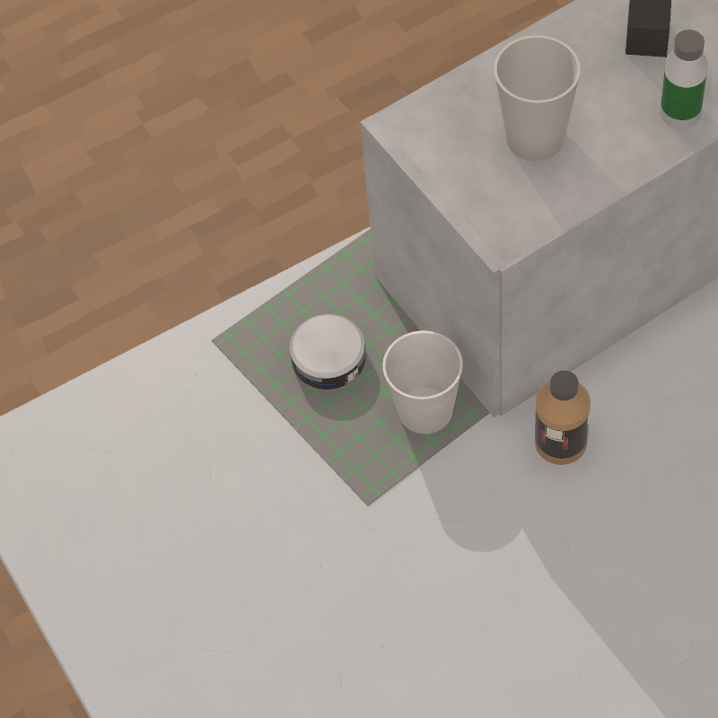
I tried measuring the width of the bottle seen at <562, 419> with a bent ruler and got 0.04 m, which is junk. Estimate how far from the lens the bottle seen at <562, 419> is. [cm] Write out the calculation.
Actual size: about 5.7 cm
Edge pixels: (536, 416), (589, 419)
Size in pixels = sqrt((589 - 536)^2 + (419 - 416)^2) = 53 px
Focal length: about 1990 px
Distance = focal length * actual size / size in pixels = 1990 * 5.7 / 53 = 214.0 cm
